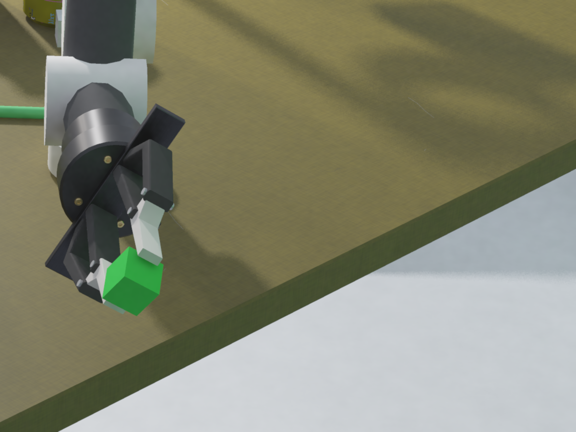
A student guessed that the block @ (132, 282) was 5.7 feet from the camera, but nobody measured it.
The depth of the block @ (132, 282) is 4.3 feet.
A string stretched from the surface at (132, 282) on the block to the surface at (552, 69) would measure 2.6 feet.
